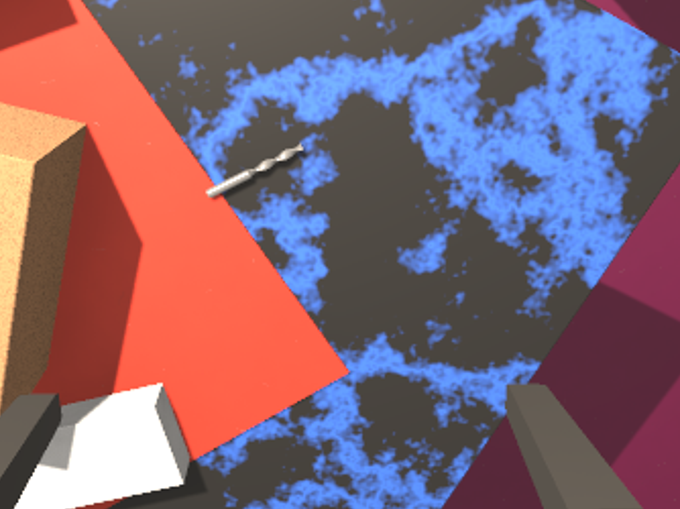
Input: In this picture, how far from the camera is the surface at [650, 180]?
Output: roughly 450 mm
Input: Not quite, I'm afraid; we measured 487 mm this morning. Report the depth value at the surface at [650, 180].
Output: 487 mm
